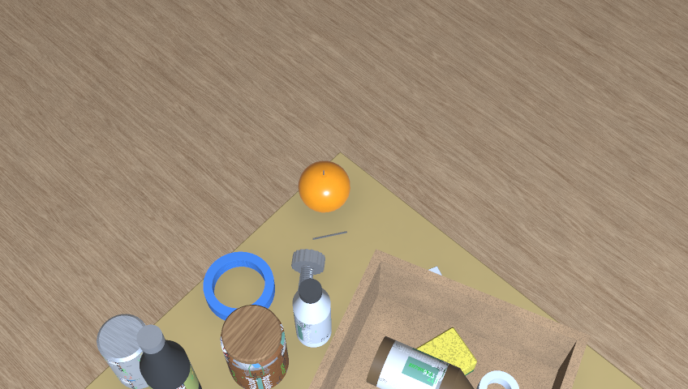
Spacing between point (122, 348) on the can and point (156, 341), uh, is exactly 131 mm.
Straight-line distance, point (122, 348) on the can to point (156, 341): 131 mm.
